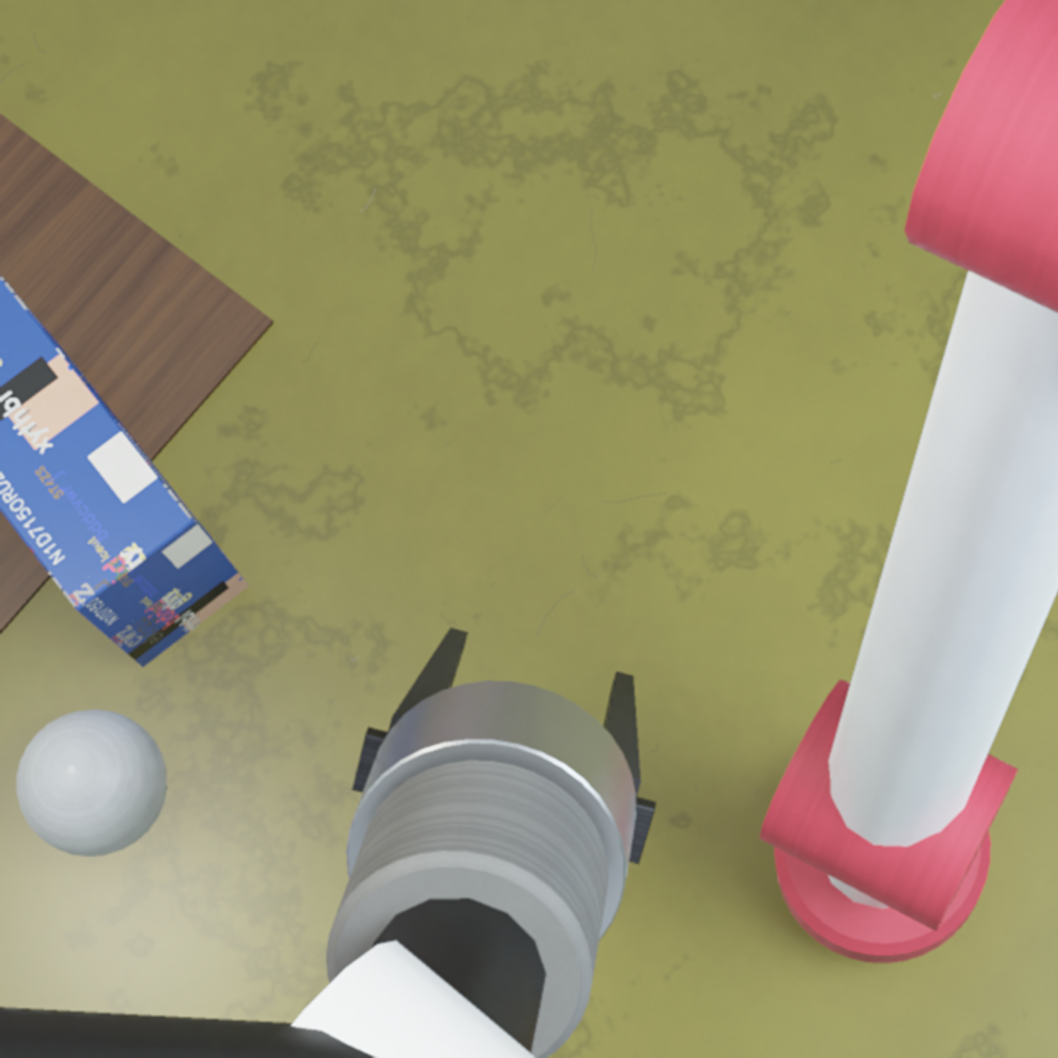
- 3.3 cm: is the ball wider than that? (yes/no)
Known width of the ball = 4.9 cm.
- yes
